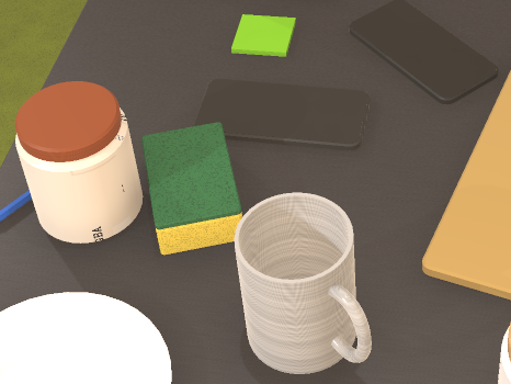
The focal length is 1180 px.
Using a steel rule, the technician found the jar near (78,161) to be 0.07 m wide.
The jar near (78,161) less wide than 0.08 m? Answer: Yes.
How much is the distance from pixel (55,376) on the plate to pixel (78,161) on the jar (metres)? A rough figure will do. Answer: 0.13 m.
